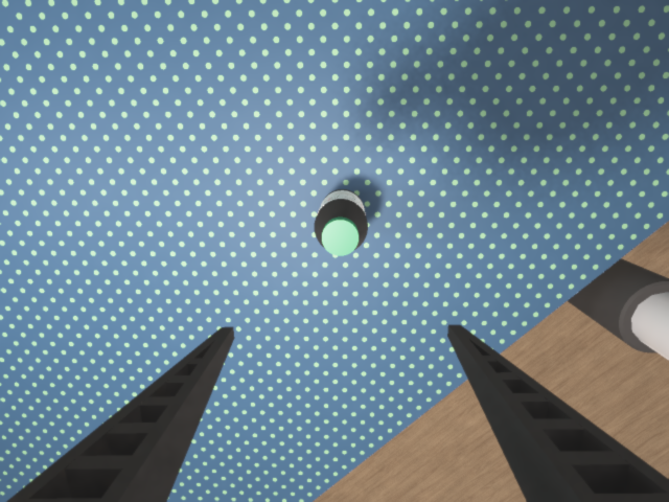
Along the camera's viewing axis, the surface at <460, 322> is 19.1 in out.
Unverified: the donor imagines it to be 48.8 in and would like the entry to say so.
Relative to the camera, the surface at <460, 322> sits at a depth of 19.1 in.
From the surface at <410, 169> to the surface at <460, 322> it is 7.7 in.
